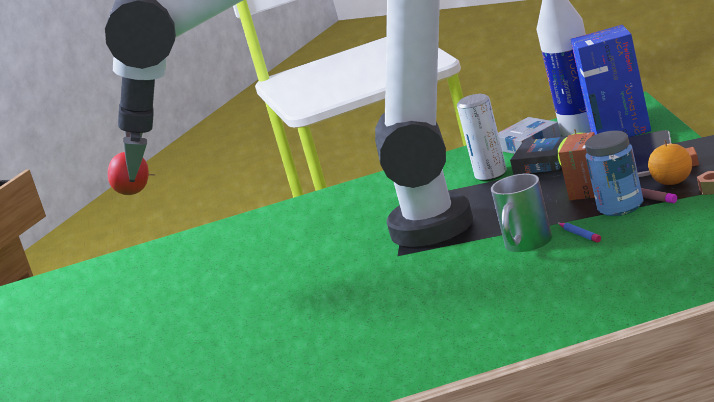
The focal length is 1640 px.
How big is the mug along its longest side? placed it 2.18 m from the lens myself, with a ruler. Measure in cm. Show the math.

Distance ≈ 218.0 cm (as stated)
Edge pixels: (512, 175), (531, 250)
Size in pixels = sqrt((531 - 512)^2 + (250 - 175)^2) = 77 px
Real size = distance * size in pixels / focal length = 218.0 * 77 / 1640 = 10.2 cm
